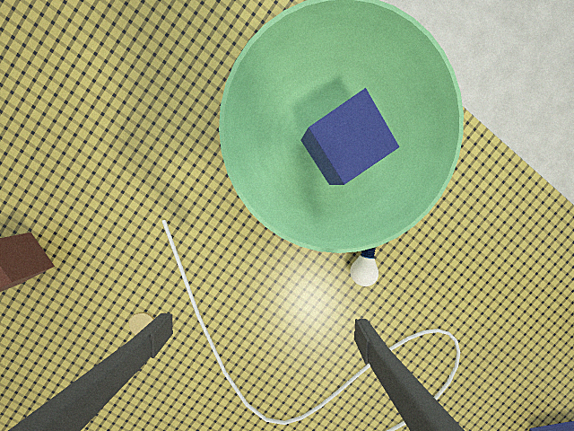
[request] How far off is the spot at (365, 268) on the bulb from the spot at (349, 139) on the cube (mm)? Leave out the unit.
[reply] 107
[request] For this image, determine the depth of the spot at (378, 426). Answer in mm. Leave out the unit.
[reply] 242
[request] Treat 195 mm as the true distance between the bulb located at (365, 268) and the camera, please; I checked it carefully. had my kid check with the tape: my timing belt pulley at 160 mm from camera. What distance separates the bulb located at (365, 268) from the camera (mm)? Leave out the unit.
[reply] 195
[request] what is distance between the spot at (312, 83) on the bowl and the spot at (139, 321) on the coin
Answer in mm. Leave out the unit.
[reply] 257
